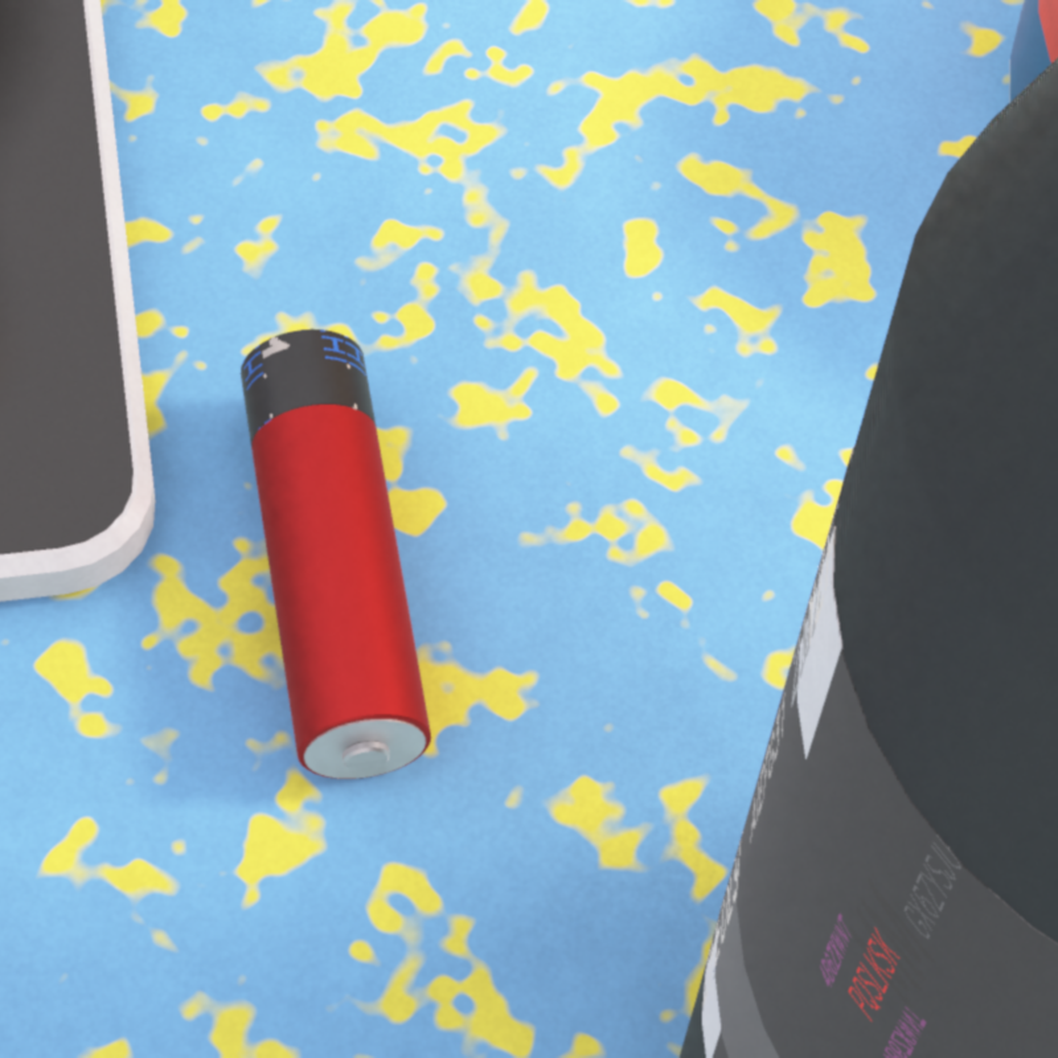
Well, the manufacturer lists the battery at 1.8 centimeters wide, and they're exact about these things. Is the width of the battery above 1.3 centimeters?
yes
